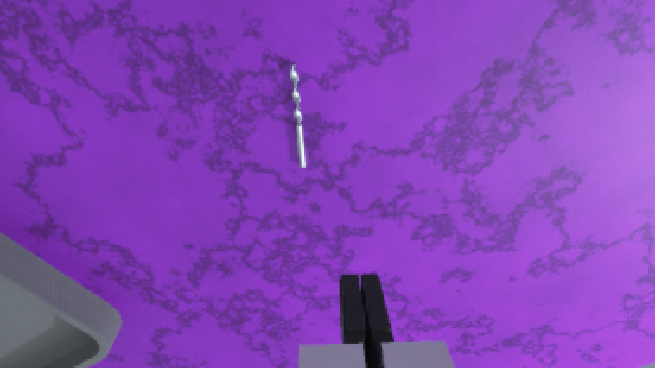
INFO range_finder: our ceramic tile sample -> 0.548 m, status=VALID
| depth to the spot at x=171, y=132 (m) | 0.219 |
